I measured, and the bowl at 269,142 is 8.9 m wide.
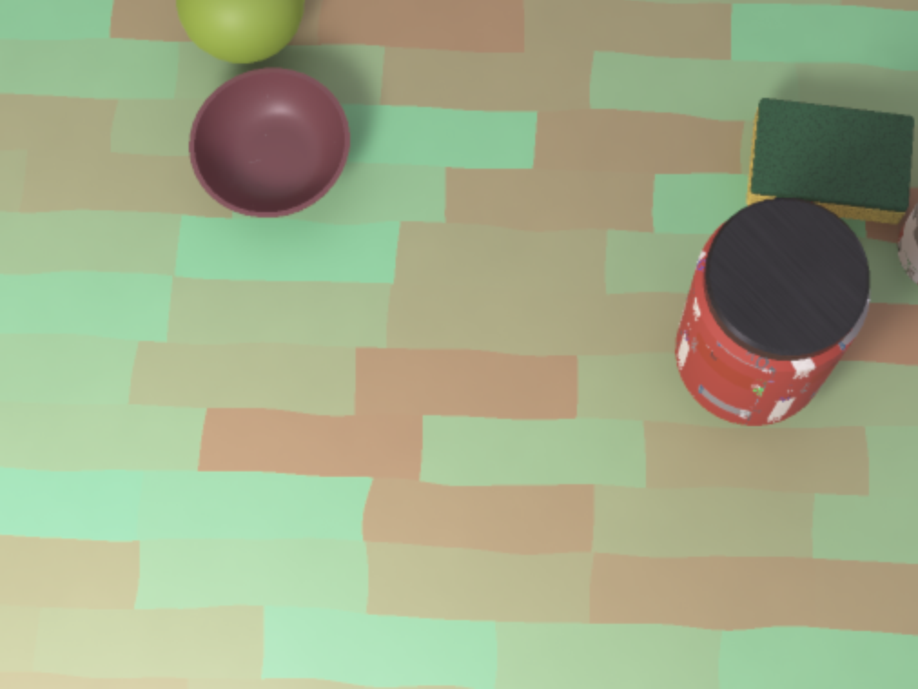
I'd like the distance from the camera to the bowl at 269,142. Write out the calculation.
8.9 m can't be right, so I'll go by the picture.
Real span ≈ 8.9 cm
Endpoints: (189, 143), (349, 143)
Apparent span = 349 - 189 = 160 px
Focal length ≈ 1690 px
Depth = focal length · real span / apparent span = 1690 · 8.9 / 160 = 94.0 cm
